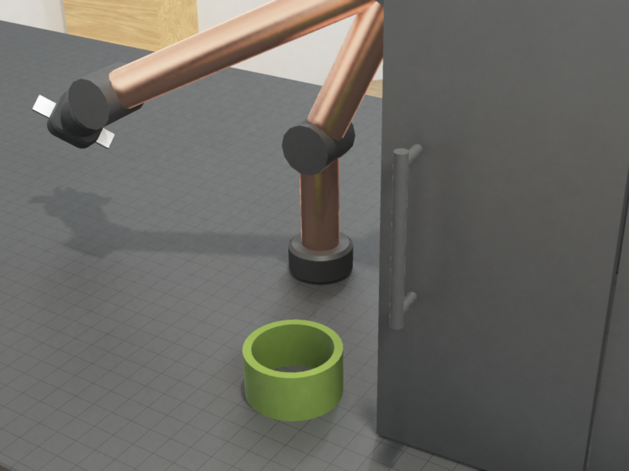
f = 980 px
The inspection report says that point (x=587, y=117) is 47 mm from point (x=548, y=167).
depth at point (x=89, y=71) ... 1734 mm
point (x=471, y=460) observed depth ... 819 mm
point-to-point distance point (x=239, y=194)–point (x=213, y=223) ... 83 mm
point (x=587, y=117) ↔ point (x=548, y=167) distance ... 47 mm
